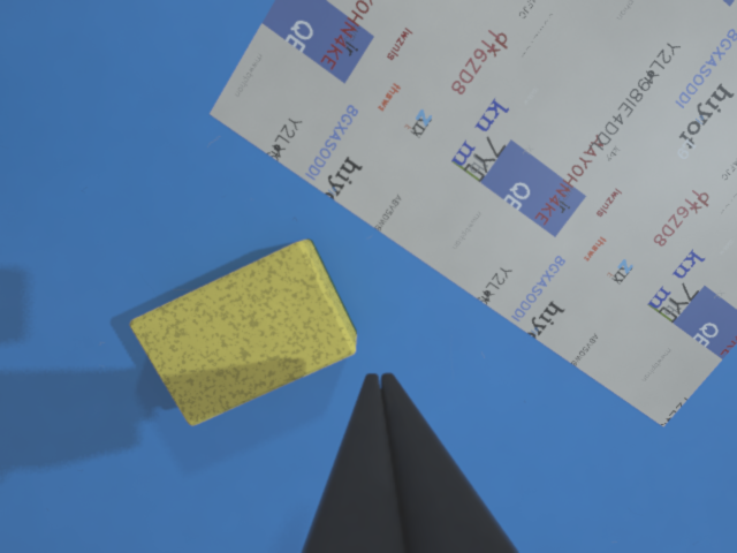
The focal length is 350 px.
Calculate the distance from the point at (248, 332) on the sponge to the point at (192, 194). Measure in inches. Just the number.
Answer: 3
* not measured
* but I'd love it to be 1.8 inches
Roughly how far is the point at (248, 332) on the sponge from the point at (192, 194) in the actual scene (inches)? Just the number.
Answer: 3
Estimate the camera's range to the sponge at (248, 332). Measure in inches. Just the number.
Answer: 6.2
